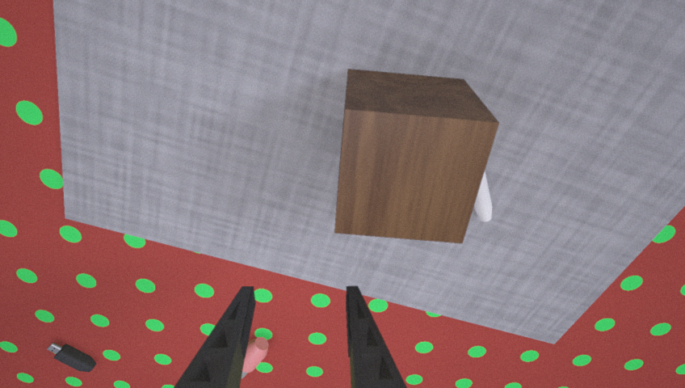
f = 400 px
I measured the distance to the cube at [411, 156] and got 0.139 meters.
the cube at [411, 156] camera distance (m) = 0.139
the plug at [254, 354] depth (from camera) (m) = 0.26
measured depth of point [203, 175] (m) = 0.204
